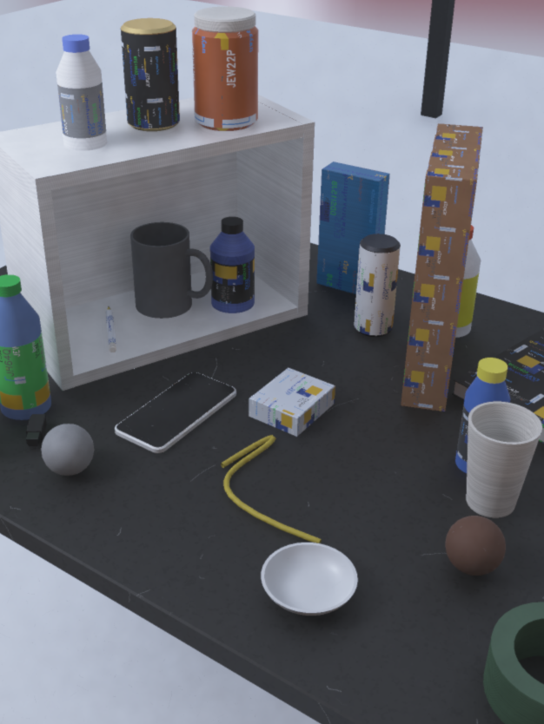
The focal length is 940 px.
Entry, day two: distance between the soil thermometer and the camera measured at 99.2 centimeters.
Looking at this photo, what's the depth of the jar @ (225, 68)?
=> I'd say 111.2 centimeters.
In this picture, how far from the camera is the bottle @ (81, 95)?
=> Maybe 106.3 centimeters.
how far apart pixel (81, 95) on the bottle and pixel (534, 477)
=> It's about 66.5 centimeters.
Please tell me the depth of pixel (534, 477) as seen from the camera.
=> Around 104.4 centimeters.
